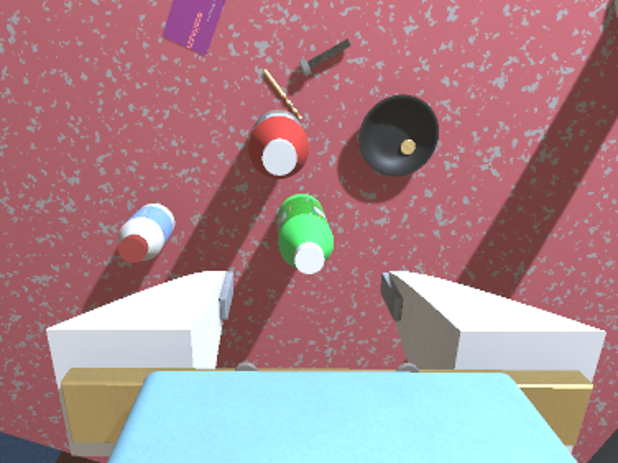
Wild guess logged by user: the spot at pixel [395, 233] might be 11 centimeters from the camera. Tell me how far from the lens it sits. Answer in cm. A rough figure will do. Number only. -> 61
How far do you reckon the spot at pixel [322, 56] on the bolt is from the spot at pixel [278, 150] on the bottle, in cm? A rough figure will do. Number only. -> 19
